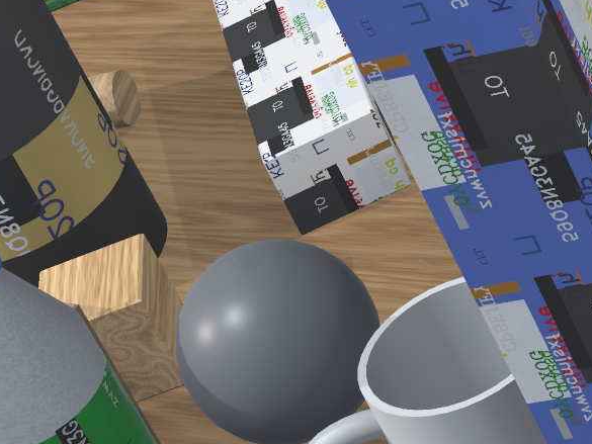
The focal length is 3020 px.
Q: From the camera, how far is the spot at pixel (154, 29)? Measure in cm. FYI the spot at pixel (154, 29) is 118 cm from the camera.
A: 118cm.
